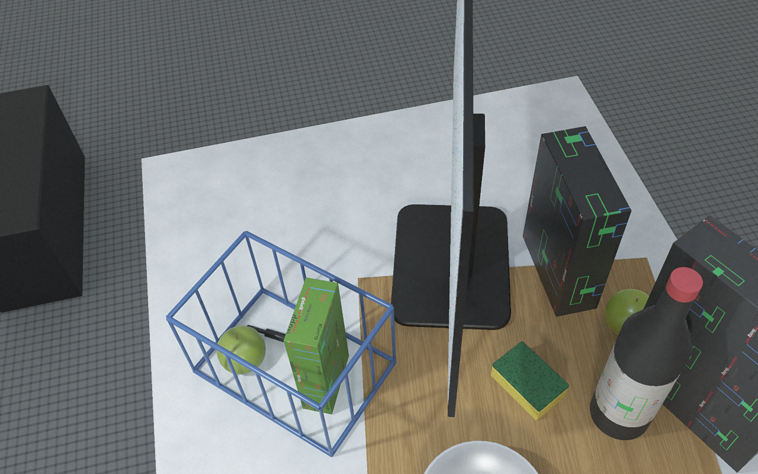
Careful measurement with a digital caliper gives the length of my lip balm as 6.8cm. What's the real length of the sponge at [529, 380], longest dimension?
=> 9cm
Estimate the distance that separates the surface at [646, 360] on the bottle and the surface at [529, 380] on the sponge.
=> 19.7cm
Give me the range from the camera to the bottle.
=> 78.9cm
